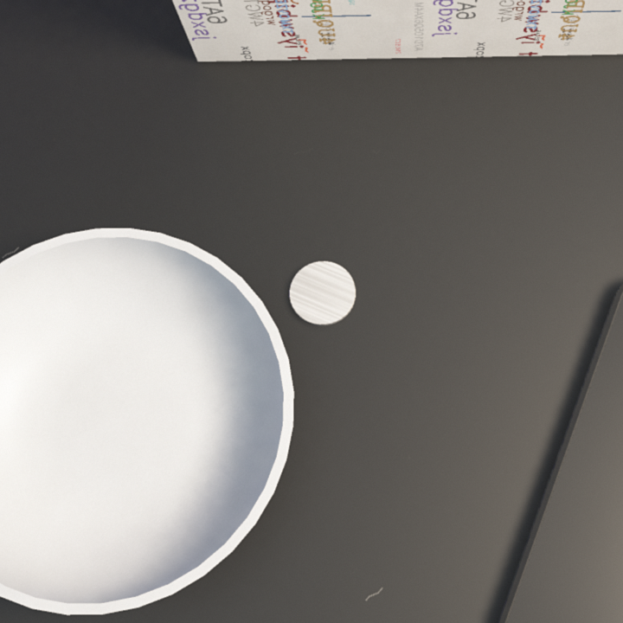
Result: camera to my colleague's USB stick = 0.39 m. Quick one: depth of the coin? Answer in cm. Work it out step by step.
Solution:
Physical size ≈ 2.2 cm
Opposite edges: (290, 293), (355, 293)
Apparent size = 355 - 290 = 65 px
Focal length ≈ 970 px
Distance = focal length * physical size / apparent size = 970 * 2.2 / 65 = 32.8 cm
